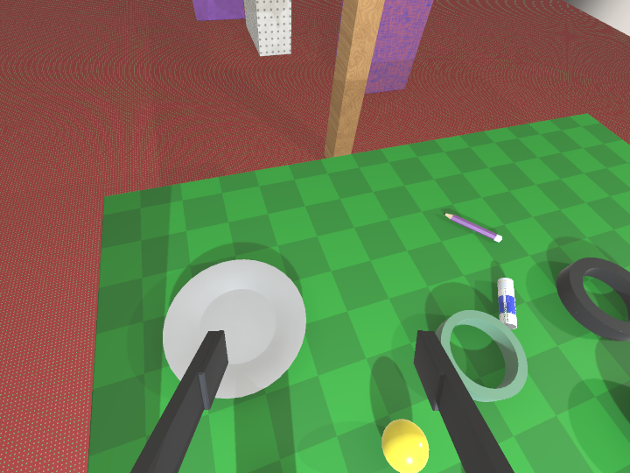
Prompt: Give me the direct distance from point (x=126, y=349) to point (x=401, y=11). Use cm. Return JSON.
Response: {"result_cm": 229.4}

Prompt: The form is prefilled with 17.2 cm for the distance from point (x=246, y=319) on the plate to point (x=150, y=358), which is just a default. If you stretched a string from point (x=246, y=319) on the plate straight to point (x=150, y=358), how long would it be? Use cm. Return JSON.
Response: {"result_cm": 10.8}

